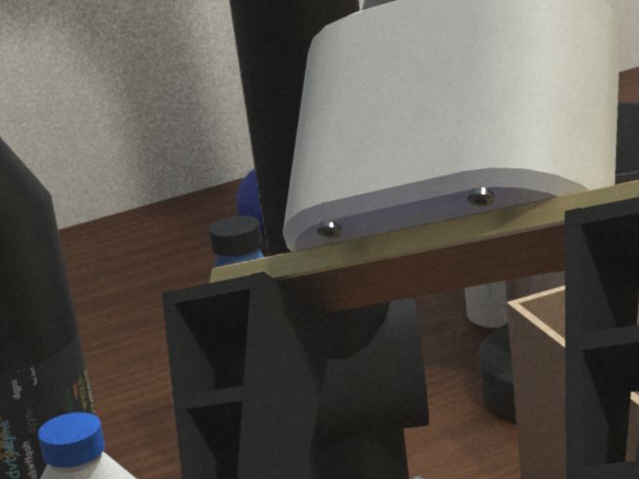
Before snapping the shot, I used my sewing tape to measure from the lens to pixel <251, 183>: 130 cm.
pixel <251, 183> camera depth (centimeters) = 130
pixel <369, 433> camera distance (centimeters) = 69.5
